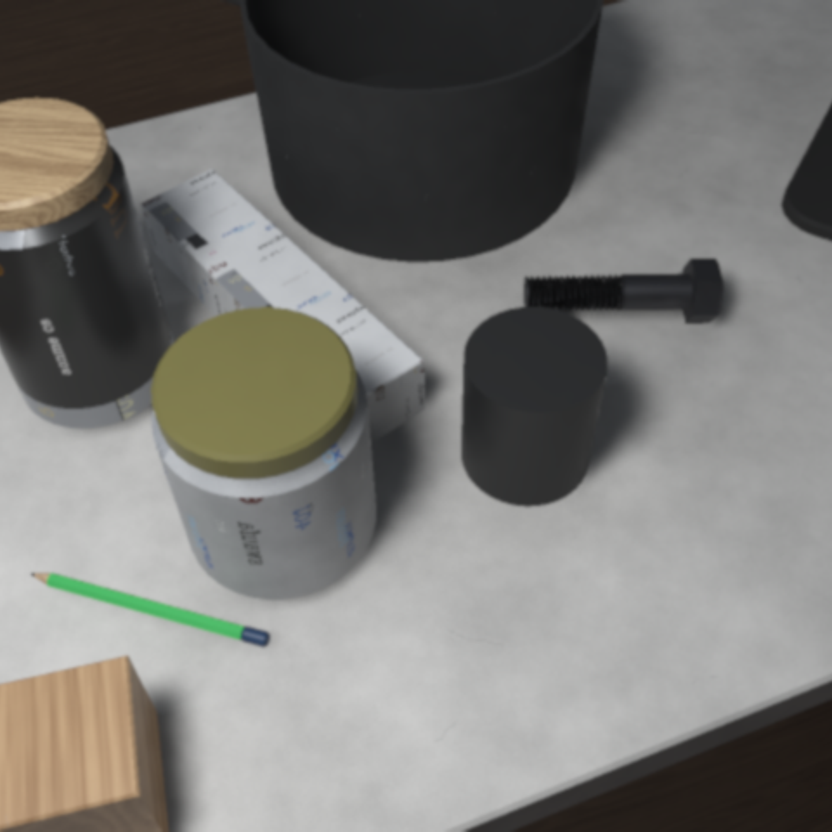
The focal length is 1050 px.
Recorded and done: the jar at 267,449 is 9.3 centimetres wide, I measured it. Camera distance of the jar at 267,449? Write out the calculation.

Actual size ≈ 9.3 cm (as stated)
Edges: (171, 485), (368, 419)
Apparent size = √((368 - 171)² + (485 - 419)²) = 208 px
Depth = focal length × actual size / apparent size = 1050 × 9.3 / 208 = 46.9 cm
